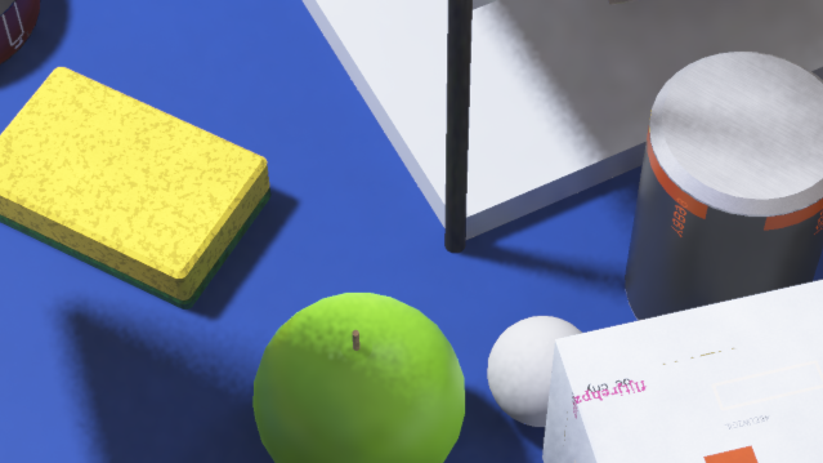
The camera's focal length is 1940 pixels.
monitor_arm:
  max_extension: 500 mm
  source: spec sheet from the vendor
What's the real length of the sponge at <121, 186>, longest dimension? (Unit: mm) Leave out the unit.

106

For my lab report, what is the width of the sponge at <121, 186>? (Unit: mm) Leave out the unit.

71

